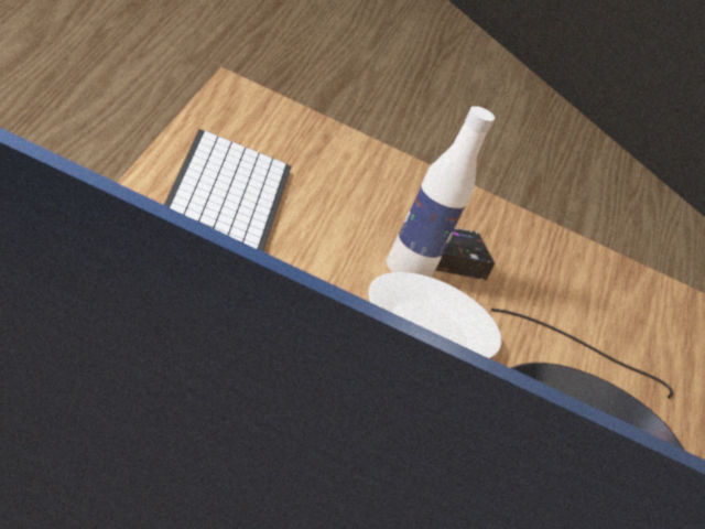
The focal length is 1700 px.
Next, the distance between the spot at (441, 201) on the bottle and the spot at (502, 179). 228 centimetres.
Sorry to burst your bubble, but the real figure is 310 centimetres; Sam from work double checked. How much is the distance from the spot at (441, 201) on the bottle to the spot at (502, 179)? 310 centimetres.
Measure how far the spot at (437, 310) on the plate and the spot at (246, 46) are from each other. 330 centimetres.
